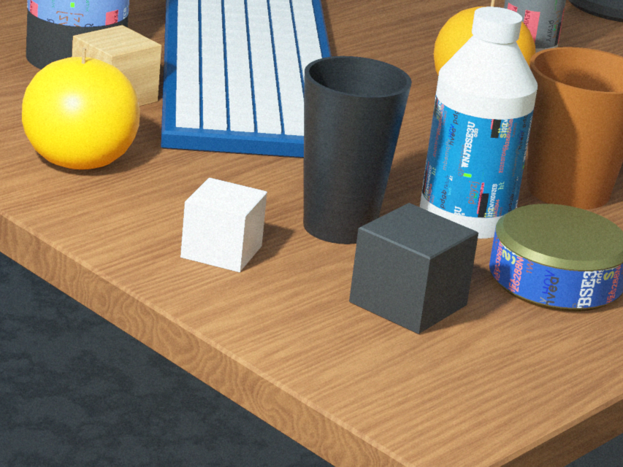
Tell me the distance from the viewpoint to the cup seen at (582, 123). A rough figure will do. Estimated at 1.17 m.
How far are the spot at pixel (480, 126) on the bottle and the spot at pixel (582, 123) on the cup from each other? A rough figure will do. ~0.09 m
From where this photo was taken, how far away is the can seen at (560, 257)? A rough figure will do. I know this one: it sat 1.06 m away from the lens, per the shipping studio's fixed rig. That's given as 1.06 m.
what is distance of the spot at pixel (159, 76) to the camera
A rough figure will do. 1.34 m from the camera.
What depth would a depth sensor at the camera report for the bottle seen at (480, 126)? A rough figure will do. 1.11 m.
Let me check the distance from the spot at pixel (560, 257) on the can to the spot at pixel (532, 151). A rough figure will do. Straight line: 0.16 m.
